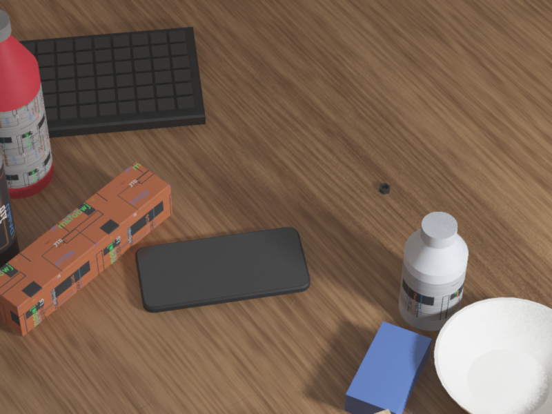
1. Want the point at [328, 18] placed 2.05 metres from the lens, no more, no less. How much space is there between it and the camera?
In camera coordinates, the point at [328, 18] has a depth of 1.65 metres.
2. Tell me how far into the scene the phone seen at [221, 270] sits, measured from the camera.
The z-distance from the camera to the phone seen at [221, 270] is 1.42 metres.
